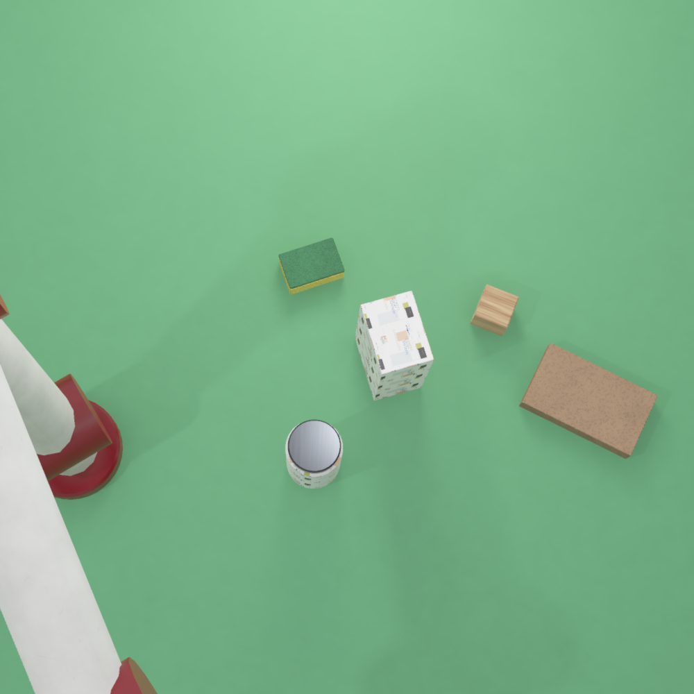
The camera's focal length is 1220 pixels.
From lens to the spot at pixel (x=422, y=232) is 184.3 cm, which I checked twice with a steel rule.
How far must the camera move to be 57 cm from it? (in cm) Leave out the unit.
127.3
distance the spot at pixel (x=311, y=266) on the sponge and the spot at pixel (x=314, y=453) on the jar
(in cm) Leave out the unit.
31.8
